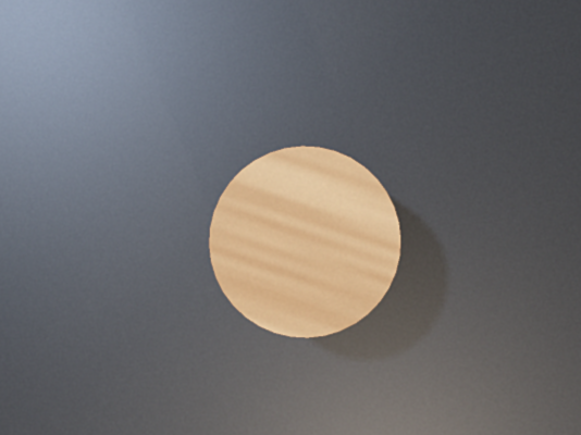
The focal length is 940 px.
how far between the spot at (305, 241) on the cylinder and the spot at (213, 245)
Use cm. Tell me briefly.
~1.9cm
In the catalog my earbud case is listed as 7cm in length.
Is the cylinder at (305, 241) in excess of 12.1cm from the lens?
yes
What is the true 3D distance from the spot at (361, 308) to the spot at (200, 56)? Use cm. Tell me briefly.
approx 8cm
